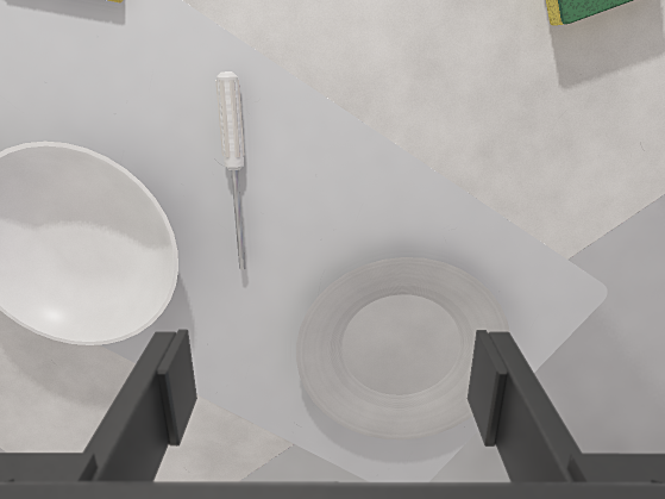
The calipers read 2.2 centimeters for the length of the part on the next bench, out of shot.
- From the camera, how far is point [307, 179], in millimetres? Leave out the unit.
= 361
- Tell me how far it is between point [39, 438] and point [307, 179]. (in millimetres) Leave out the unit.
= 353
